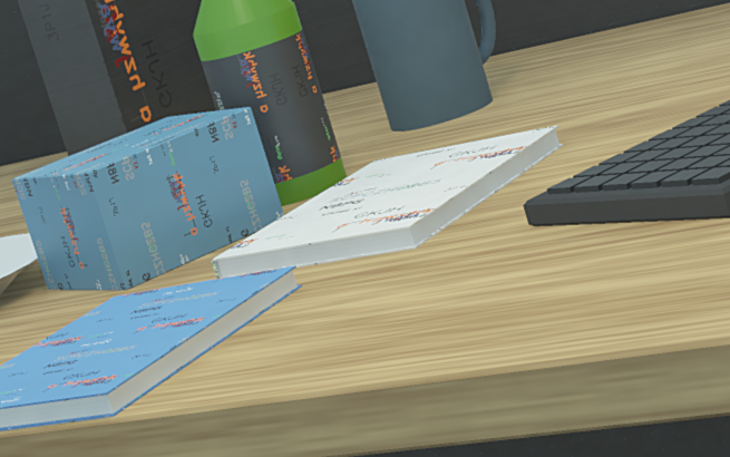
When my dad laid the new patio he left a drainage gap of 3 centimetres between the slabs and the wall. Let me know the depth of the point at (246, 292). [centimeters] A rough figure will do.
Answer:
105 centimetres.
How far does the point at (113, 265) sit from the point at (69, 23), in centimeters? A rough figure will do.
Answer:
32 centimetres.
